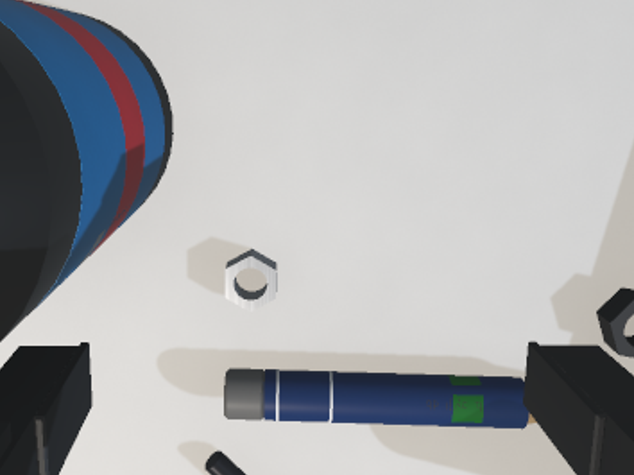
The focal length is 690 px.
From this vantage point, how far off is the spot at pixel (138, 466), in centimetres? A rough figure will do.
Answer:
Around 24 cm.
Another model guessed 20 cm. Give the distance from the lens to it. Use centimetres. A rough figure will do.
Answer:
Around 24 cm.
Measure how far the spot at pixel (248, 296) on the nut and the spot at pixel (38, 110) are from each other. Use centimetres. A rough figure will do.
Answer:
Around 12 cm.
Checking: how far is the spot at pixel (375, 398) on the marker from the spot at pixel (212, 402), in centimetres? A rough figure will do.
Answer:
Around 6 cm.
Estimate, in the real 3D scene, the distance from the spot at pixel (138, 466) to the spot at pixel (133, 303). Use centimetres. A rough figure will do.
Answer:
Around 6 cm.
